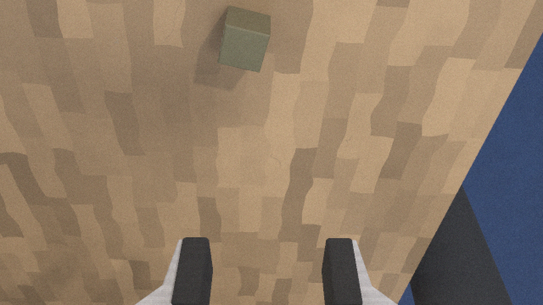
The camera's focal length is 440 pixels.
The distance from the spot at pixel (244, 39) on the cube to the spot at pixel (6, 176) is 20.9 cm.
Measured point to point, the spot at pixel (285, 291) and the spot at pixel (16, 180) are 24.5 cm apart.
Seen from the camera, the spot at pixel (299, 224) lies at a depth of 34 cm.
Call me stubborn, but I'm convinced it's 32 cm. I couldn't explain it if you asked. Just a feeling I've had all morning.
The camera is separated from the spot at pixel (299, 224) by 34 cm.
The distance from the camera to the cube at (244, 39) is 20.8 cm.
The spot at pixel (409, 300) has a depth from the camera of 206.8 cm.
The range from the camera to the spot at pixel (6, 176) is 30.5 cm.
